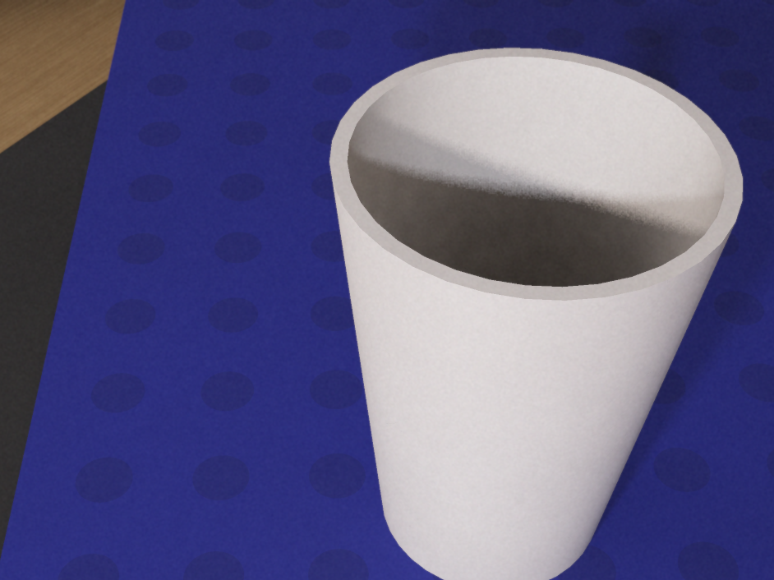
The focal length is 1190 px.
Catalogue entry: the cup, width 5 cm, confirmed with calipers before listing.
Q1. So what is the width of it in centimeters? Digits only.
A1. 5

